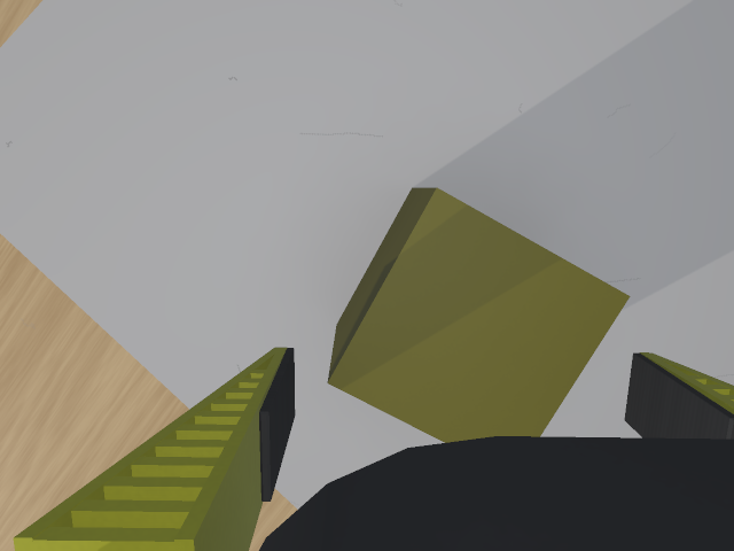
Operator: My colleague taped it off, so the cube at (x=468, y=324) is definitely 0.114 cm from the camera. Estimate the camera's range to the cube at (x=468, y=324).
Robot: About 0.114m, going by the photo. Is 0.114 cm a typo?
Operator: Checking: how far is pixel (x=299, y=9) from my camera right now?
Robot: roughly 0.149m
